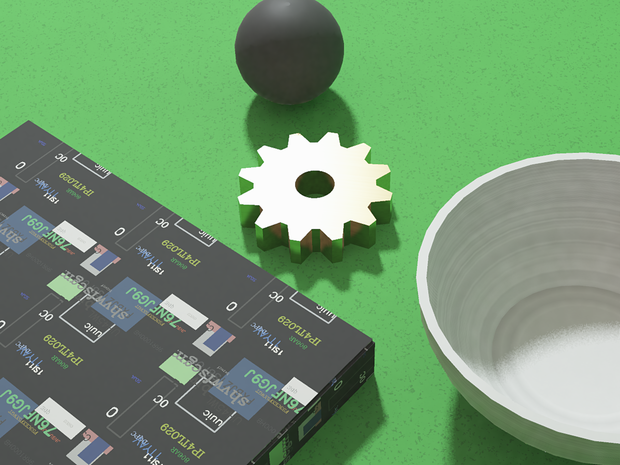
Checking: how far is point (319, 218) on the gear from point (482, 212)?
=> roughly 58 millimeters
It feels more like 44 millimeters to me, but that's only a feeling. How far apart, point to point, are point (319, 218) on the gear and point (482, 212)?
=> Estimated: 58 millimeters.
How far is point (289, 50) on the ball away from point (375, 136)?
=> It's about 48 millimeters.
